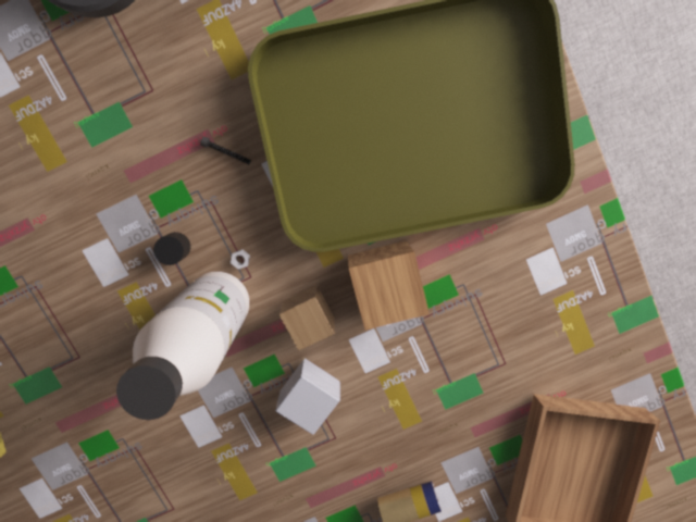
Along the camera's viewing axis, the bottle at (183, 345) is 29 cm out.
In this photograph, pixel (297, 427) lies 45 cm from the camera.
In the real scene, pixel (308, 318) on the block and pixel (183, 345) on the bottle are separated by 12 cm, point to point.
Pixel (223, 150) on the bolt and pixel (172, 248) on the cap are 8 cm apart.
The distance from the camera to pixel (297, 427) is 45 cm.
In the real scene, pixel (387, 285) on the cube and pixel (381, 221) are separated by 6 cm, point to point.
